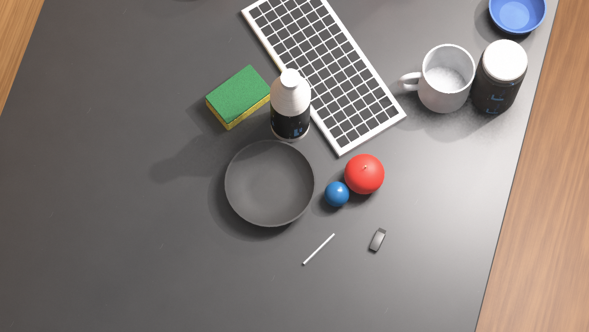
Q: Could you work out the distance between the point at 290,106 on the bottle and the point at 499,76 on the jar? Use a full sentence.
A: From the point at 290,106 on the bottle to the point at 499,76 on the jar it is 1 ft.
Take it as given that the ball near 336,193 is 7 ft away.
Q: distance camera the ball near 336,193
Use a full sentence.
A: The depth at the ball near 336,193 is 7 ft.
